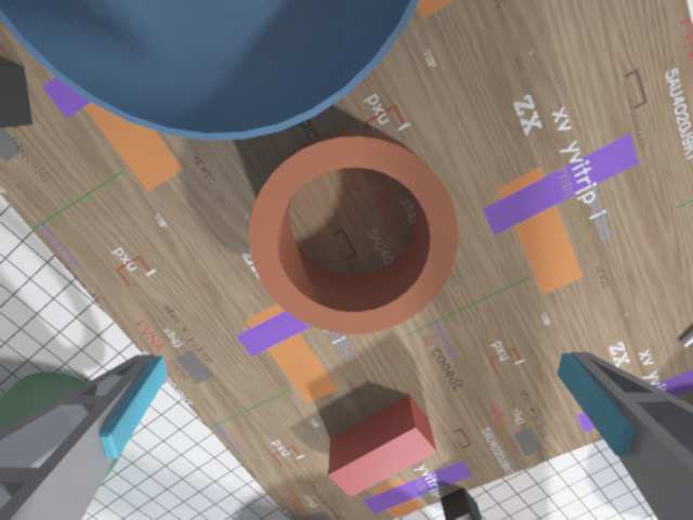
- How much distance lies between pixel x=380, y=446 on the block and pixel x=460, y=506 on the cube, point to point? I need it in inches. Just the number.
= 4
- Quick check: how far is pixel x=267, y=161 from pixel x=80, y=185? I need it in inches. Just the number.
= 4
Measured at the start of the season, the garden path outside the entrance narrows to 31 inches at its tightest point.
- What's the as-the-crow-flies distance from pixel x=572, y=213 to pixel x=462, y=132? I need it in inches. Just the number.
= 3
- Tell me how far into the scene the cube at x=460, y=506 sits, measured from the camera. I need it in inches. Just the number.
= 13
